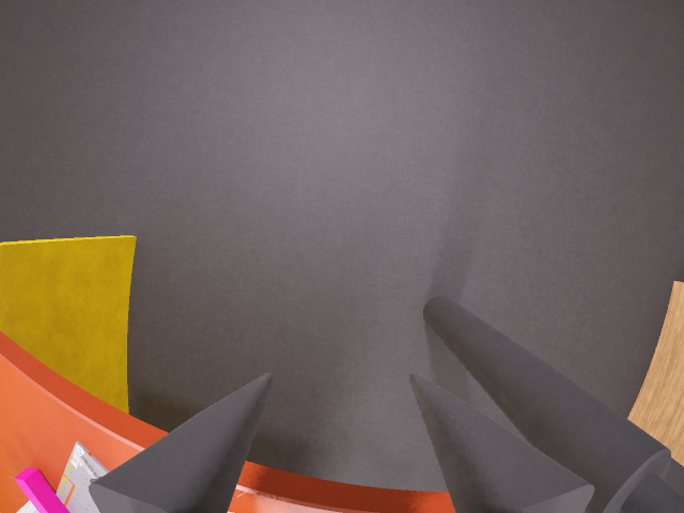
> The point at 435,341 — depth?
Somewhere near 80cm.
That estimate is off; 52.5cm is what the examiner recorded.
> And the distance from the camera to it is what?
52.5cm.
